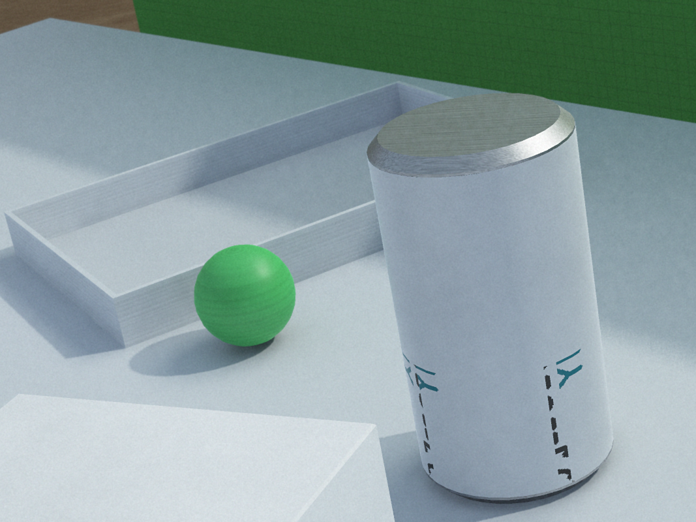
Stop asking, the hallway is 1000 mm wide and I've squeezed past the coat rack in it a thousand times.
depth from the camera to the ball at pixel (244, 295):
619 mm
